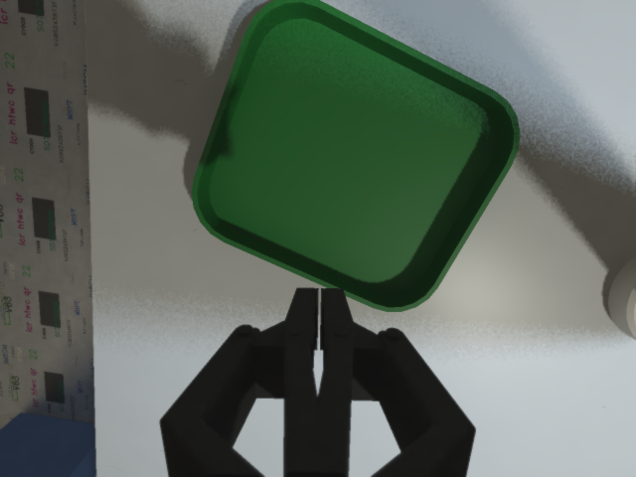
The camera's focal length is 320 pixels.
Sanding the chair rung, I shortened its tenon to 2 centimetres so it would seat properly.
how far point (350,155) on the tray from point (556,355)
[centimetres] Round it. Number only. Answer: 25
